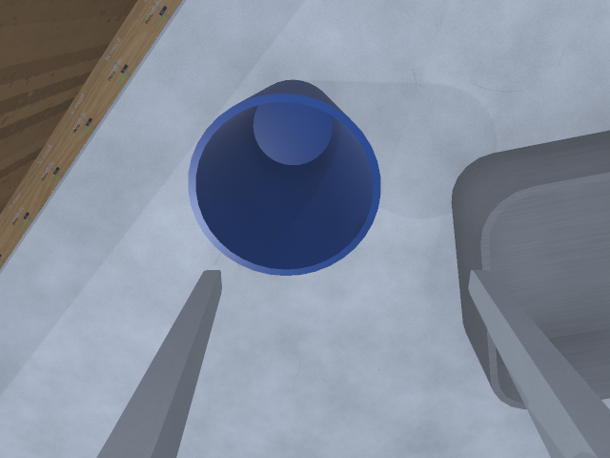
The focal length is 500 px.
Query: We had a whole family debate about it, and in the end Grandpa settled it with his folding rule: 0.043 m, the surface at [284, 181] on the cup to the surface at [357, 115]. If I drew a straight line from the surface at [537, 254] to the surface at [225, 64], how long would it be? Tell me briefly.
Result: A string stretched from the surface at [537, 254] to the surface at [225, 64] would measure 0.166 m.
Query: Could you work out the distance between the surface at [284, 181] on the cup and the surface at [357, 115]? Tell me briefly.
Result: Straight-line distance, the surface at [284, 181] on the cup to the surface at [357, 115]: 0.043 m.
